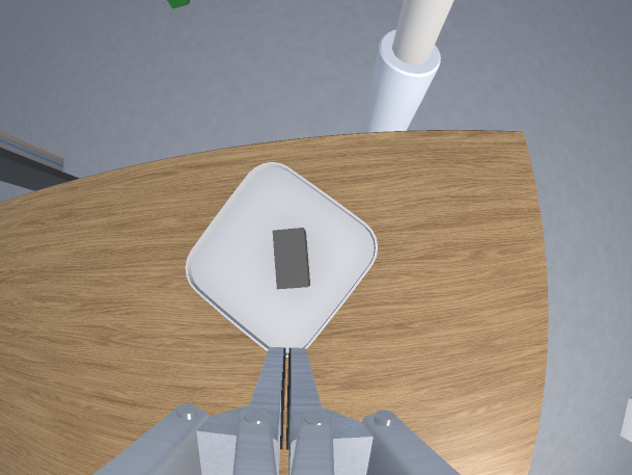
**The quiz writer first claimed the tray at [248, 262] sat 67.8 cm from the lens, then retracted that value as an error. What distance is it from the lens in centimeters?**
36.7 cm

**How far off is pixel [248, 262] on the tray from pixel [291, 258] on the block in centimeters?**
6.7 cm

